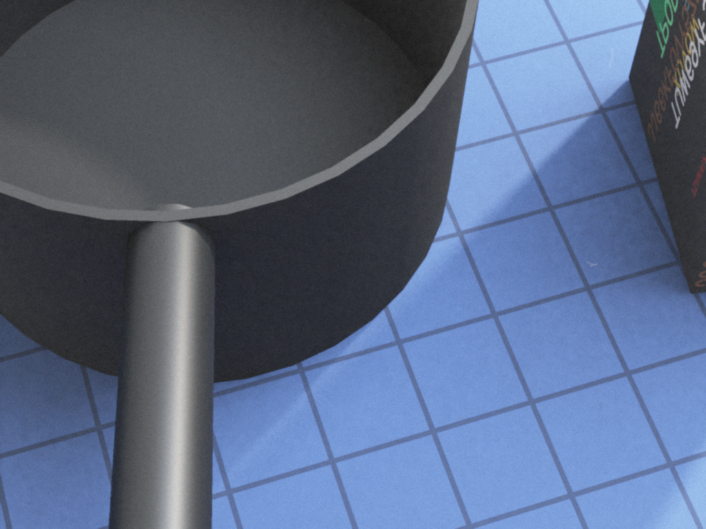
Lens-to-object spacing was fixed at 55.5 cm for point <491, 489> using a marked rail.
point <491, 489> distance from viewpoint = 55.5 cm
